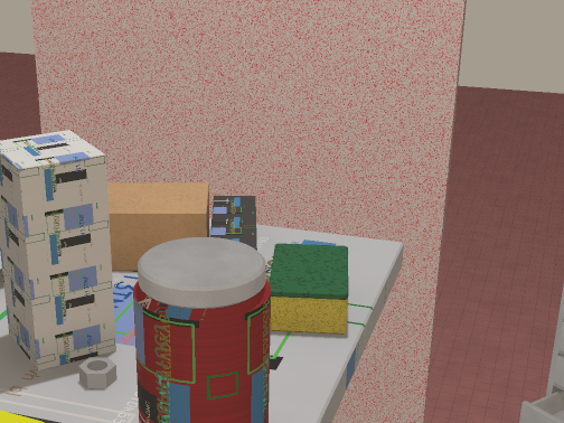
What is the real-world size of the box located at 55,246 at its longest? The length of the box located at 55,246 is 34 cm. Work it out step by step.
Actual span: about 34.0 cm (given)
There's nothing to calculate: the length is 34.0 cm.
